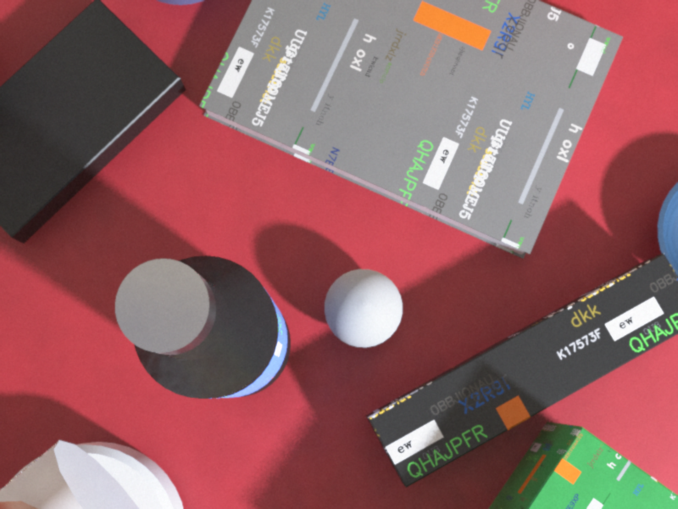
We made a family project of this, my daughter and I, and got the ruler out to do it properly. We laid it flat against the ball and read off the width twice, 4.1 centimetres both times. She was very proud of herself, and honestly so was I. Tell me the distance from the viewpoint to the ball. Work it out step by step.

Physical size ≈ 4.1 cm, as given
Edges: (325, 307), (402, 307)
Size in the image = 402 - 325 = 77 px
Focal length ≈ 910 px
Distance from the camera = focal length × physical size / size in the image = 910 × 4.1 / 77 = 48.5 cm
